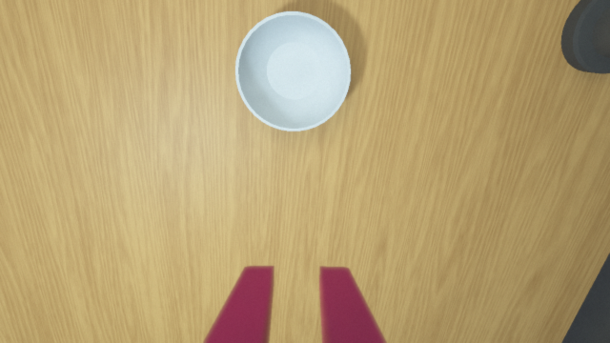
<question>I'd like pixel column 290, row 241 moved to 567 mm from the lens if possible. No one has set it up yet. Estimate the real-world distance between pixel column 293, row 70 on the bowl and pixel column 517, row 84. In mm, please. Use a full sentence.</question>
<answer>Measured point to point, pixel column 293, row 70 on the bowl and pixel column 517, row 84 are 260mm apart.</answer>
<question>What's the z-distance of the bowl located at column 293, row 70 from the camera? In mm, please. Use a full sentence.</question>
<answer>Seen from the camera, the bowl located at column 293, row 70 lies at a depth of 365mm.</answer>
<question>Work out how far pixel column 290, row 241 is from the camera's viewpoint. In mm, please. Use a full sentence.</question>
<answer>Relative to the camera, pixel column 290, row 241 sits at a depth of 458mm.</answer>
